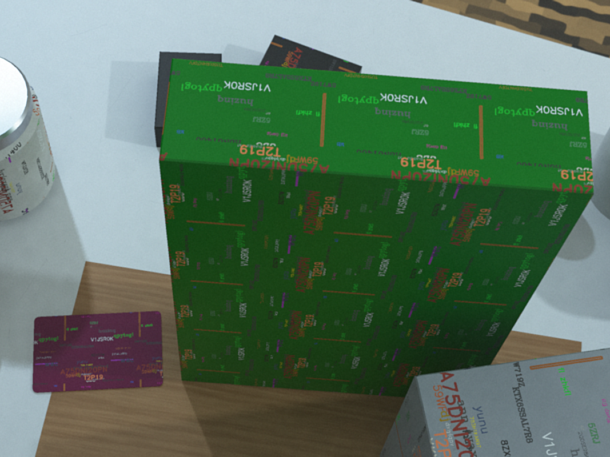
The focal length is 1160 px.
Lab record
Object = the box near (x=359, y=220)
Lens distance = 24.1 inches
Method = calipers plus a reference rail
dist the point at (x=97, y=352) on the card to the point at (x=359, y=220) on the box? 13 inches
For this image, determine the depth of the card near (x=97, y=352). 34.2 inches
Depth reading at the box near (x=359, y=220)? 24.1 inches
